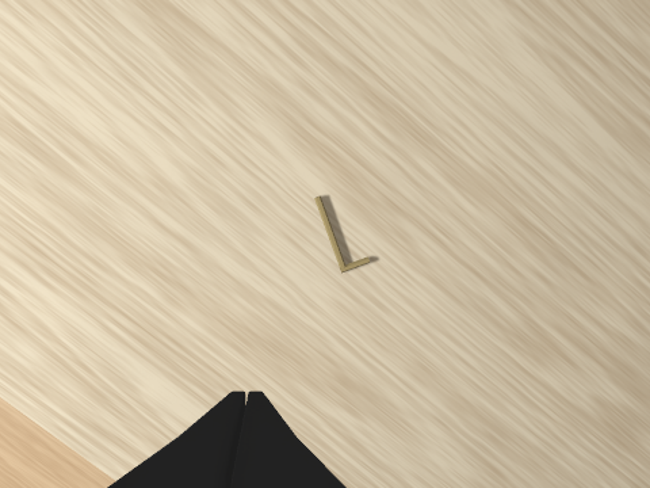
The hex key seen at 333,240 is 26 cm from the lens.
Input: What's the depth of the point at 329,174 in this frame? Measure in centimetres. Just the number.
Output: 25.8
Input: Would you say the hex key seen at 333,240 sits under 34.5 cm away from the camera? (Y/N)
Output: Y
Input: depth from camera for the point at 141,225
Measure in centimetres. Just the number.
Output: 25.3
